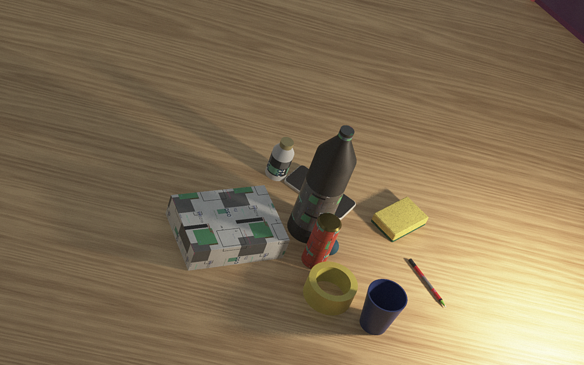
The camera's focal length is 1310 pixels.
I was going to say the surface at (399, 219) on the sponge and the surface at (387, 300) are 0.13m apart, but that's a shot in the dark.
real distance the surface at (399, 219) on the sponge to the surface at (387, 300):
0.27m
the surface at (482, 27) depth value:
3.57m
